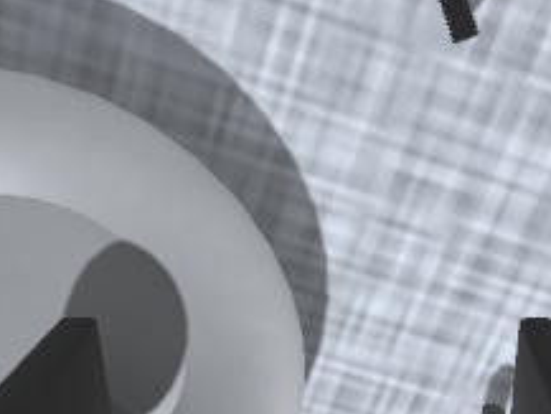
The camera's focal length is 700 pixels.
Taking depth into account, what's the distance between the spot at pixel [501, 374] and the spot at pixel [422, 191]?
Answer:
As the crow flies, the spot at pixel [501, 374] to the spot at pixel [422, 191] is 2.8 in.
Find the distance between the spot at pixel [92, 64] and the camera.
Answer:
Along the camera's viewing axis, the spot at pixel [92, 64] is 8.2 in out.
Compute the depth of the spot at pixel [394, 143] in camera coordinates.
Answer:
The camera is separated from the spot at pixel [394, 143] by 8.1 in.
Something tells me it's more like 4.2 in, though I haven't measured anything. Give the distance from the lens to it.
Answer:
In camera coordinates, the spot at pixel [394, 143] has a depth of 8.1 in.
